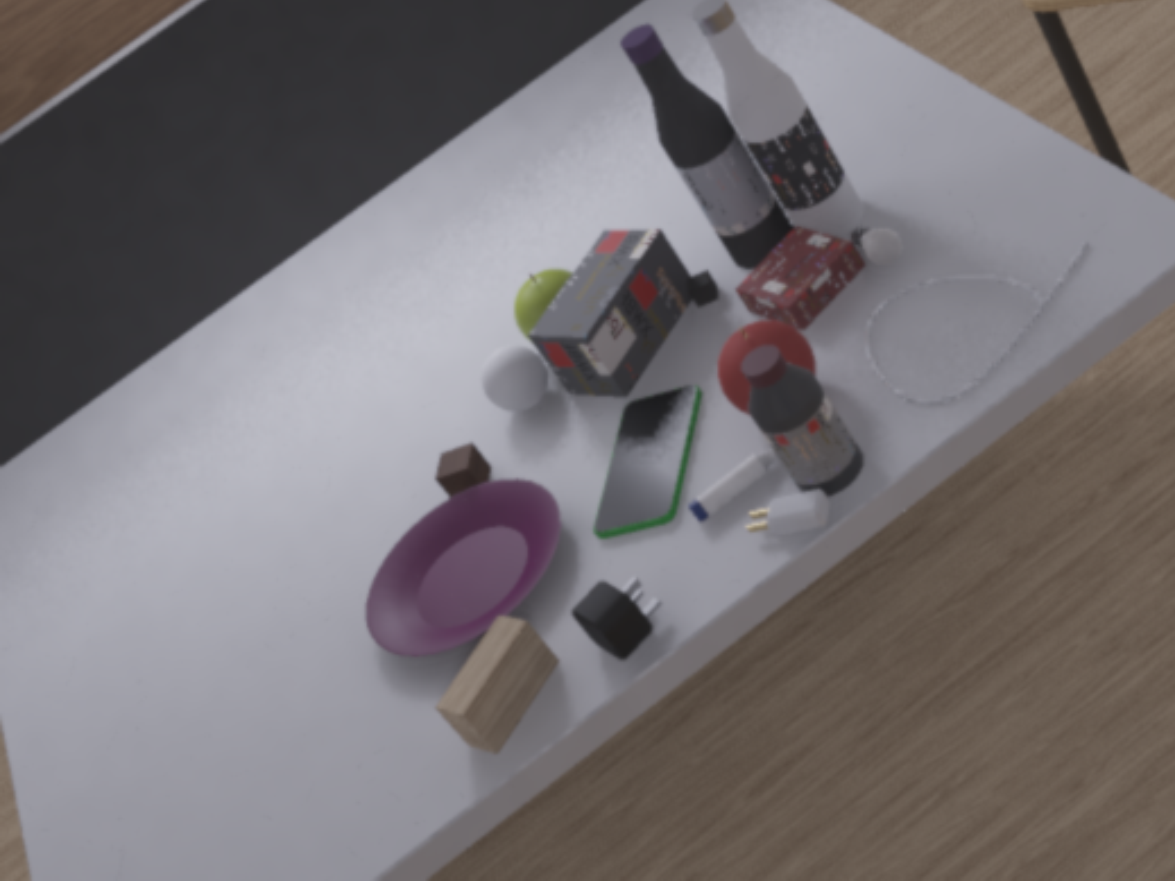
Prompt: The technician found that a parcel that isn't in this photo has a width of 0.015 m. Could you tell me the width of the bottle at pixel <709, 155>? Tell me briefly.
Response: In reality, the bottle at pixel <709, 155> is 0.06 m wide.

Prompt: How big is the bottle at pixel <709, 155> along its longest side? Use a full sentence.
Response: The overall length of the bottle at pixel <709, 155> works out to 0.23 m.

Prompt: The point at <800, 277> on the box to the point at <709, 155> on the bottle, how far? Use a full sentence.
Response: Between the point at <800, 277> on the box and the point at <709, 155> on the bottle, the distance is 0.13 m.

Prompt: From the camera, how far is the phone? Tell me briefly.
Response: The depth at the phone is 1.56 m.

